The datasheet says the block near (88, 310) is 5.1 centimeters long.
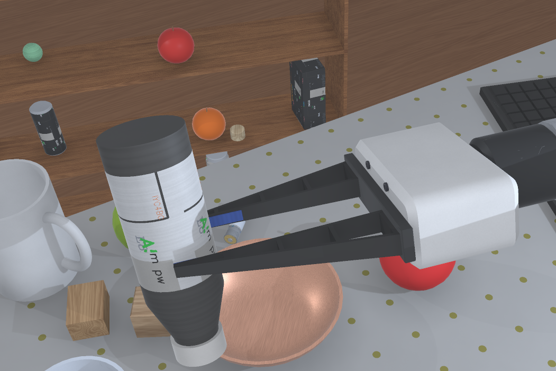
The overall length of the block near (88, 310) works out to 5.1 centimeters.
